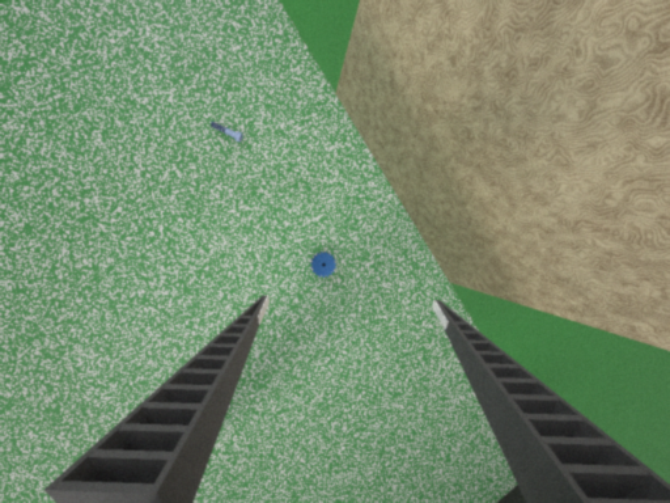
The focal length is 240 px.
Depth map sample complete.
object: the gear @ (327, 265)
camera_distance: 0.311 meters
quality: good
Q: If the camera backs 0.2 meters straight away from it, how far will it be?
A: That would be 0.511 meters.
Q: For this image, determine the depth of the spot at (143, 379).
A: 0.301 meters.
